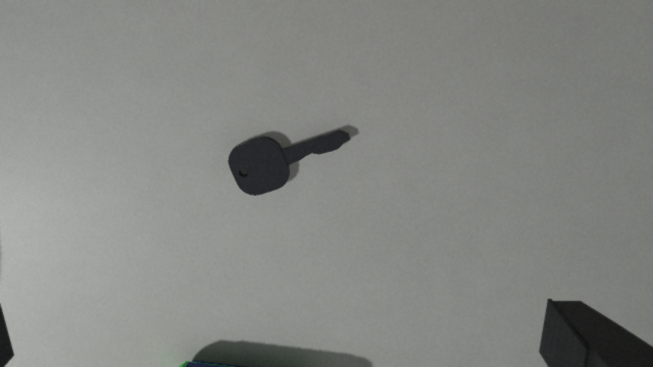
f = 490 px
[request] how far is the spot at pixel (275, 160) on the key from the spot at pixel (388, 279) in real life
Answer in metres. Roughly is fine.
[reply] 0.07 m
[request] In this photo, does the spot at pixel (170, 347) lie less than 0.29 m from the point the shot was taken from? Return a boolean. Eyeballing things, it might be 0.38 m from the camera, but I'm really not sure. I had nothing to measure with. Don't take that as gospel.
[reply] true
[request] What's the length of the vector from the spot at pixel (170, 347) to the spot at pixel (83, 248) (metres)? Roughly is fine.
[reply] 0.06 m
